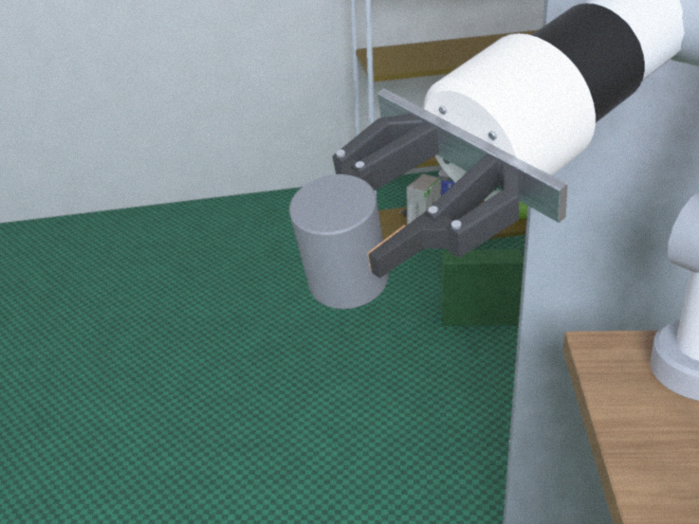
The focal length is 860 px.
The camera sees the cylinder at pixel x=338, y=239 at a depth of 15 inches.
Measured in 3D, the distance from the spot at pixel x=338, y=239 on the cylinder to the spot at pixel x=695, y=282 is 21 inches.
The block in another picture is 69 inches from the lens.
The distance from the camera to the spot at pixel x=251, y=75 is 110 inches.
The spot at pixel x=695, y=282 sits 31 inches from the camera.
